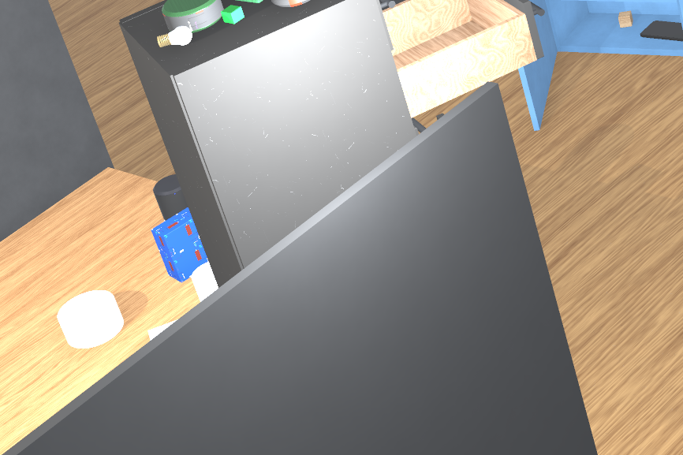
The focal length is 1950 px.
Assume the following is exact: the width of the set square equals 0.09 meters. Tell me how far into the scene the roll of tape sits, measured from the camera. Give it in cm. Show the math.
Physical span ≈ 10.1 cm
Edge pixels: (62, 331), (118, 307)
Span in pixels = √((118 - 62)² + (331 - 307)²) = 61 px
Distance = focal length · physical span / span in pixels = 1950 · 10.1 / 61 = 322.9 cm
